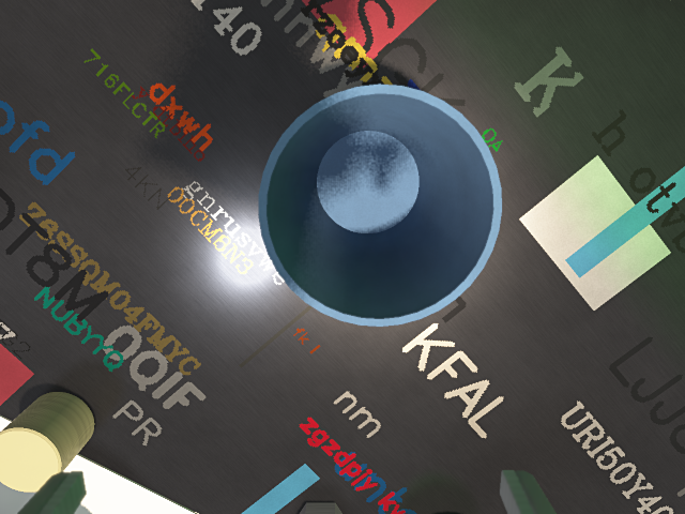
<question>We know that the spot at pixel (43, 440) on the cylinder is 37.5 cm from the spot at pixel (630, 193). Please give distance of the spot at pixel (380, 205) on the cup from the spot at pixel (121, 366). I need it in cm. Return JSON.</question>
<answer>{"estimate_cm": 19.8}</answer>
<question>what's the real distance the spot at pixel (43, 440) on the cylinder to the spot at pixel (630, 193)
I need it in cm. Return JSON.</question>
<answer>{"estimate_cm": 37.5}</answer>
